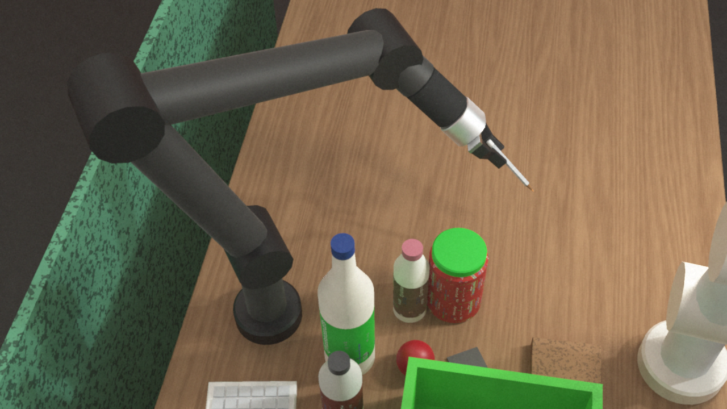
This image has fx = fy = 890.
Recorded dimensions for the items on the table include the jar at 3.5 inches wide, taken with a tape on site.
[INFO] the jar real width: 3.5 inches.
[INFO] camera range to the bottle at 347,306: 50.9 inches.
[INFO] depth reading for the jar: 55.2 inches.
